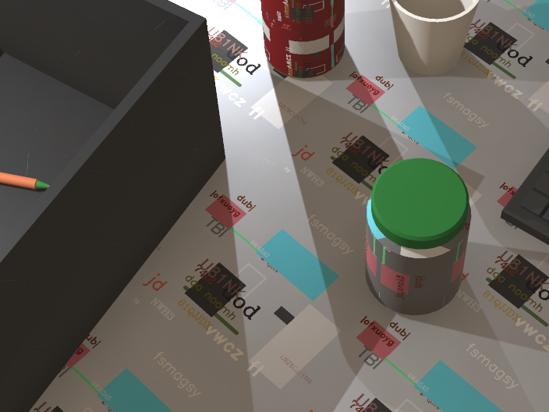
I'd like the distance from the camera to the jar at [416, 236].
approximately 85.3 cm

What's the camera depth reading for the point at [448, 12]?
approximately 106.1 cm

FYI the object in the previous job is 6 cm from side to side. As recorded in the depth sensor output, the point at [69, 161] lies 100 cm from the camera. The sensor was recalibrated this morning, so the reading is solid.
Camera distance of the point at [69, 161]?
100 cm

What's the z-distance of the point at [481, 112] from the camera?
approximately 101 cm

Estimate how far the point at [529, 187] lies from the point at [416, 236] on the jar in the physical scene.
approximately 16.1 cm

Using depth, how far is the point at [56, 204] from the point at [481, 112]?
approximately 37 cm

